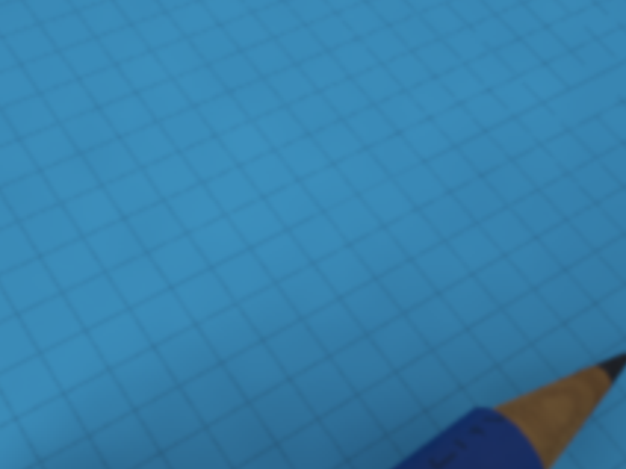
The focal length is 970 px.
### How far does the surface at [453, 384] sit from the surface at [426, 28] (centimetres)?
They're about 8.4 centimetres apart.

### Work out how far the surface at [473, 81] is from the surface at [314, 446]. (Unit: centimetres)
My estimate is 8.9 centimetres.

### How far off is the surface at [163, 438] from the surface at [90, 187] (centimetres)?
That's roughly 4.9 centimetres.

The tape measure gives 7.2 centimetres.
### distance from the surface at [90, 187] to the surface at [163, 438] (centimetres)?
7.2 centimetres, as you mentioned.

